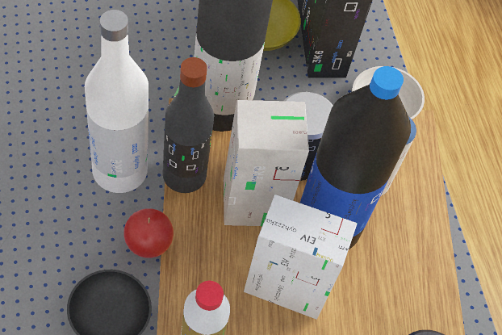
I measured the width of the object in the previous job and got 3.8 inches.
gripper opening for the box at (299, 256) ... 3.7 inches.
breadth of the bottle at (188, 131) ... 2.3 inches.
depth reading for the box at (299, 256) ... 36.8 inches.
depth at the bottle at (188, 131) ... 40 inches.
